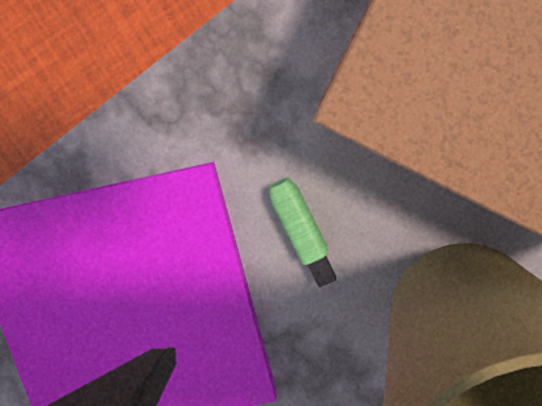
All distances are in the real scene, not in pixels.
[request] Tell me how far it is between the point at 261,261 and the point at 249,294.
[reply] Somewhere around 1.6 cm.
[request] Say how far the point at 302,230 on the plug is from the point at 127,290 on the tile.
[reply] Straight line: 8.2 cm.
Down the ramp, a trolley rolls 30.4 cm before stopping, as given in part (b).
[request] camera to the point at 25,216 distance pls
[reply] Its depth is about 24.7 cm.
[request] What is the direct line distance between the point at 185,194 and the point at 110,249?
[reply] ~4.1 cm
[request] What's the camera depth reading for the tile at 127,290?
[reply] Depth: 25.1 cm.
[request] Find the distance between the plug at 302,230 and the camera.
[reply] It's about 22.8 cm away.
